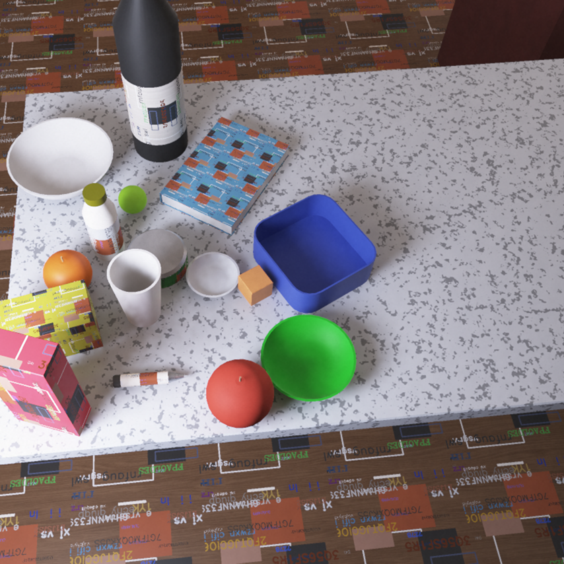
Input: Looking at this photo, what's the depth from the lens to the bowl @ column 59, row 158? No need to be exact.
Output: Roughly 42 inches
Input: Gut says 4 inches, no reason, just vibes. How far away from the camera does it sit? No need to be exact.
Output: Roughly 42 inches
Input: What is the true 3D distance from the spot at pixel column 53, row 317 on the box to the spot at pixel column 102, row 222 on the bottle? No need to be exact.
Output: Roughly 6 inches
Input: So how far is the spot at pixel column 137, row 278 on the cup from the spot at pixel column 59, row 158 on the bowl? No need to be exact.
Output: Roughly 12 inches
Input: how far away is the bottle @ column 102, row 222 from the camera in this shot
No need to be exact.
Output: Roughly 35 inches
